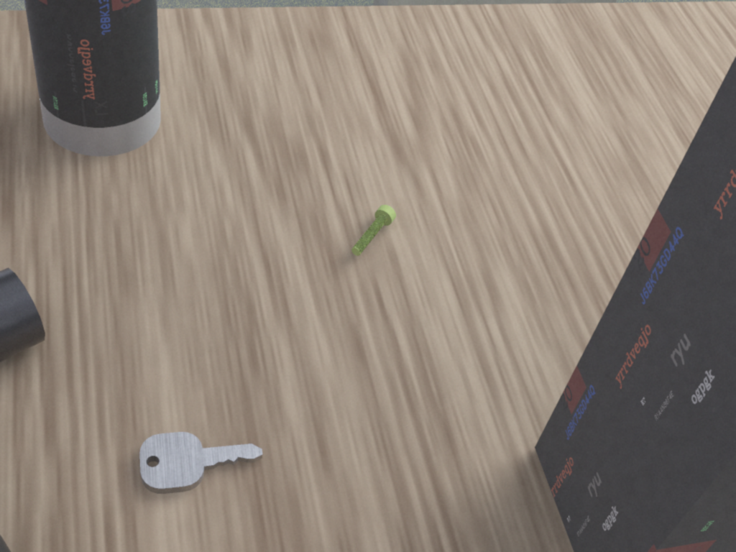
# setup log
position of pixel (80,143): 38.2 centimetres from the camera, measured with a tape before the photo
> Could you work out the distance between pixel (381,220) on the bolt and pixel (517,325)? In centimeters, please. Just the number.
6.7
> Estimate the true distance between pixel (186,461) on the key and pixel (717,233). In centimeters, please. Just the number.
17.2
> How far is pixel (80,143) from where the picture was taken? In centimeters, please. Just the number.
38.2
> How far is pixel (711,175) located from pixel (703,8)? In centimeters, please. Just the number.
34.2
